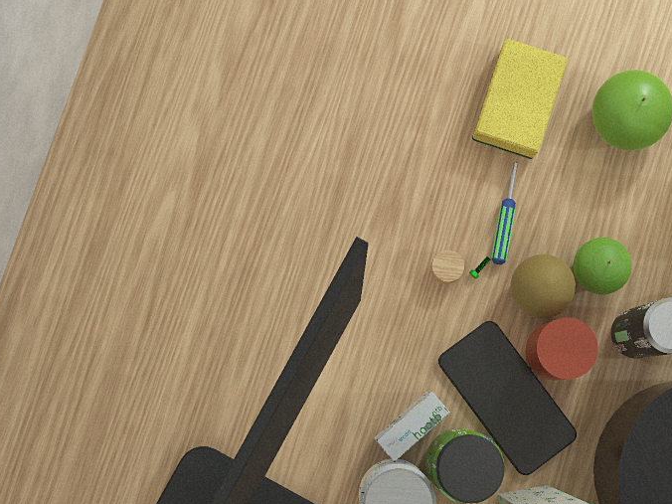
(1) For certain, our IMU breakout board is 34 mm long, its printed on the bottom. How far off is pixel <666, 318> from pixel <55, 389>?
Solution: about 625 mm
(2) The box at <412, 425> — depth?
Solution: about 1036 mm
